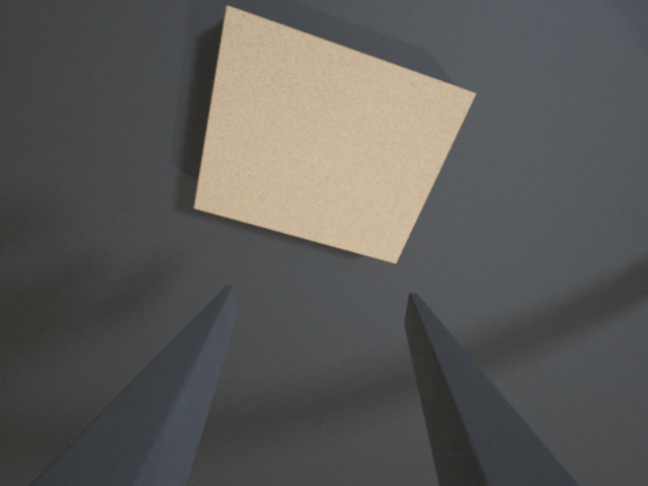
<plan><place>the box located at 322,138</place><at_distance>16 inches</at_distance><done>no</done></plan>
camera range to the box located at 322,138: 12.1 inches
